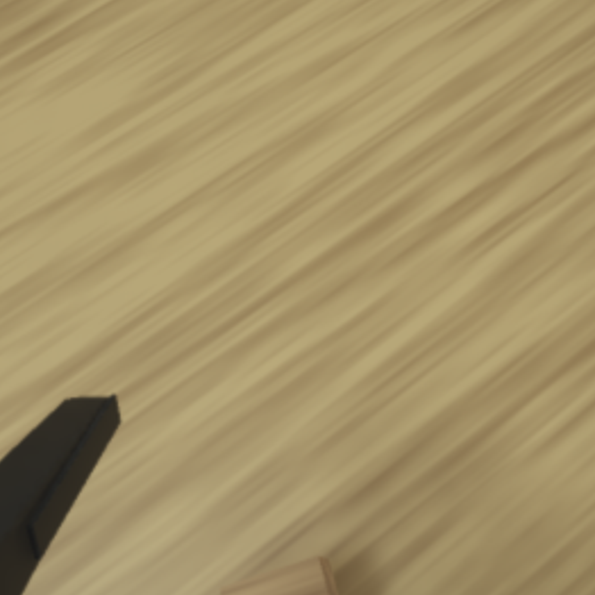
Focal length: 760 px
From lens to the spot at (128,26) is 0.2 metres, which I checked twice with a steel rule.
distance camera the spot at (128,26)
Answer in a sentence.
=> The depth of the spot at (128,26) is 0.2 metres.
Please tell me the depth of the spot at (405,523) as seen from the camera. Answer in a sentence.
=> The spot at (405,523) is at a depth of 0.146 metres.
